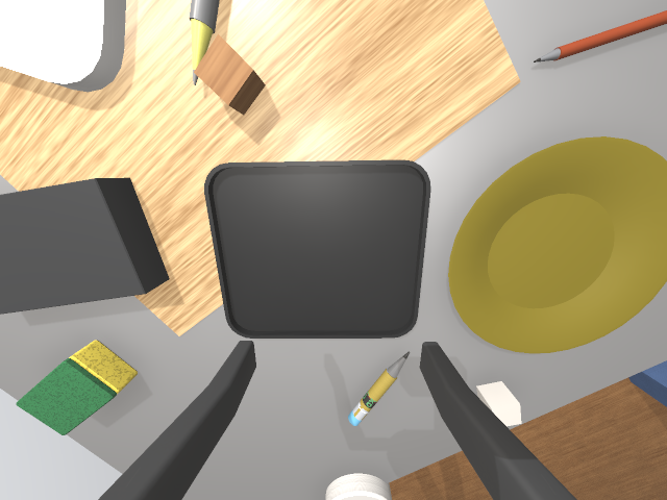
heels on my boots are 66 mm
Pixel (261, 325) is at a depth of 245 mm.
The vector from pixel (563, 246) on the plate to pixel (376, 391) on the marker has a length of 229 mm.
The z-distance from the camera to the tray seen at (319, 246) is 219 mm.
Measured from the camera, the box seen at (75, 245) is 191 mm away.
